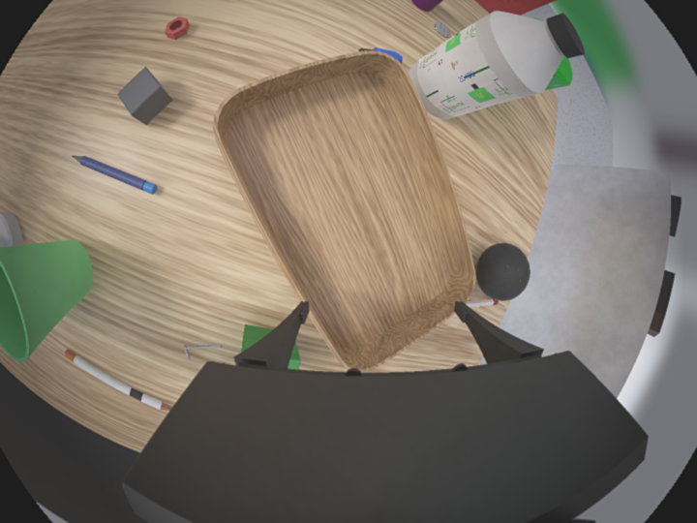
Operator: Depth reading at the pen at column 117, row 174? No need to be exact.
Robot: 12 centimetres
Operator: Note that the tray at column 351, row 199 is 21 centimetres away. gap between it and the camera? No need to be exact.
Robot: 21 centimetres
